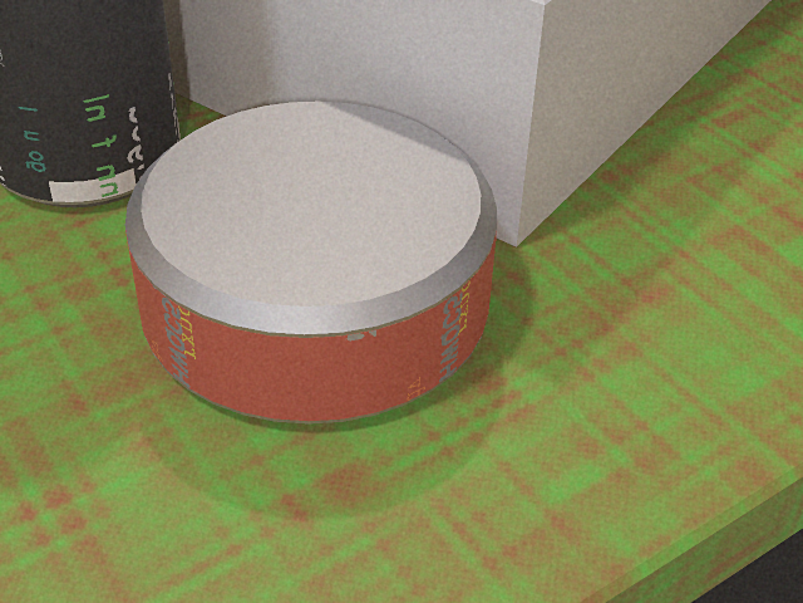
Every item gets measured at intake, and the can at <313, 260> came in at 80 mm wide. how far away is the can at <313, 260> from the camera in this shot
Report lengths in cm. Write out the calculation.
Real size = 8.0 cm (from the question)
Edge pixels: (131, 262), (493, 262)
Apparent size = 493 - 131 = 362 px
Focal length ≈ 1160 px
Distance from the camera = focal length · real size / apparent size = 1160 · 8.0 / 362 = 25.6 cm
